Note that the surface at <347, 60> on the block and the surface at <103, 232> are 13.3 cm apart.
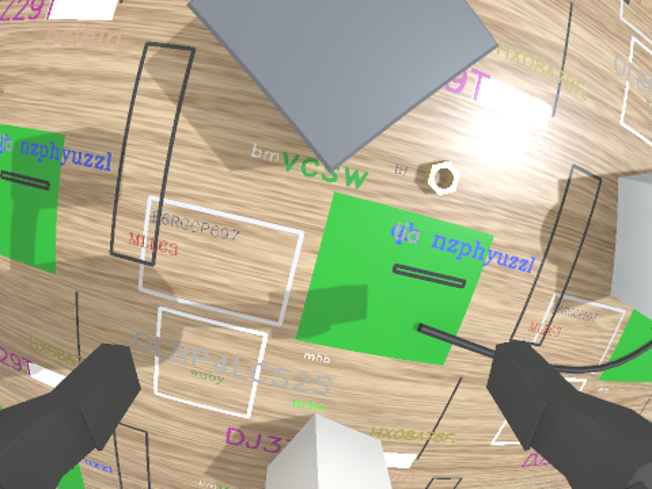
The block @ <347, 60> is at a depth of 8.4 cm.
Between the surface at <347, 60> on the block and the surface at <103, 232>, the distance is 13.3 cm.
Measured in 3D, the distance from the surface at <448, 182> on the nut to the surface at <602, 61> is 11.4 cm.
